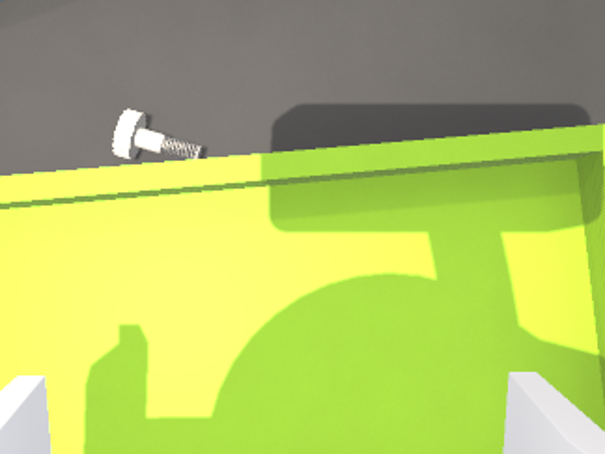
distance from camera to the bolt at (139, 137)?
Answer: 18.2 cm.
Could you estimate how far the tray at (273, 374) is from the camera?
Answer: 18.8 cm.
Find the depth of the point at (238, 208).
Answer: 19 cm.
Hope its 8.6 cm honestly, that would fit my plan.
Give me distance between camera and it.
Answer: 19 cm.
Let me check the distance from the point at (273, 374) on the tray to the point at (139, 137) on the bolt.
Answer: 8.1 cm.
